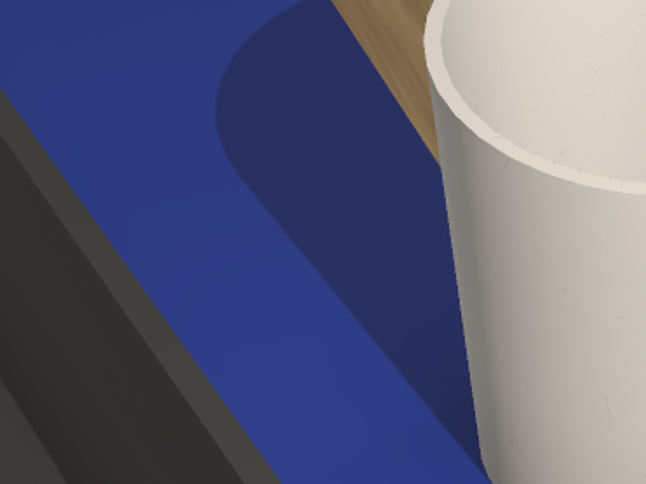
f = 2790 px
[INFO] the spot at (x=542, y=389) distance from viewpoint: 19.8 inches
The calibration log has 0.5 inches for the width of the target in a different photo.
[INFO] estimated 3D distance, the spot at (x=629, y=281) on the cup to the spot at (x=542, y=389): 1.5 inches
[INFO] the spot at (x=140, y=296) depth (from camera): 18.7 inches
